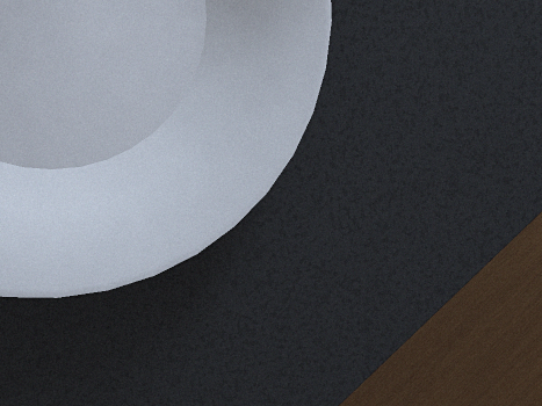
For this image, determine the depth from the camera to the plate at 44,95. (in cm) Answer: Around 26.5 cm.
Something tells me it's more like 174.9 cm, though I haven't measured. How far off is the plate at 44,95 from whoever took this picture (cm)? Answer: Around 26.5 cm.
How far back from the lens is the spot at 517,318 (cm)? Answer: Around 114.2 cm.
